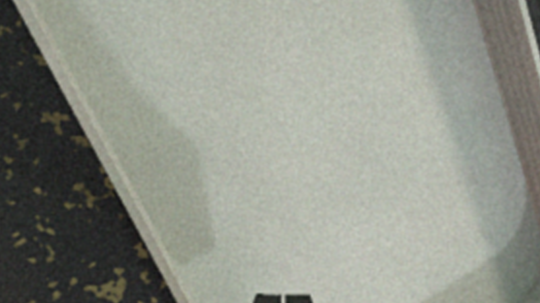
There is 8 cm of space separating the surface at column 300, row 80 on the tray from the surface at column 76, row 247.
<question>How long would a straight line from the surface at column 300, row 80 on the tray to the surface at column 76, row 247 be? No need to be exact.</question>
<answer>8 cm</answer>
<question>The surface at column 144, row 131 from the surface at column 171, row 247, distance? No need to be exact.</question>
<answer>Approximately 3 cm</answer>
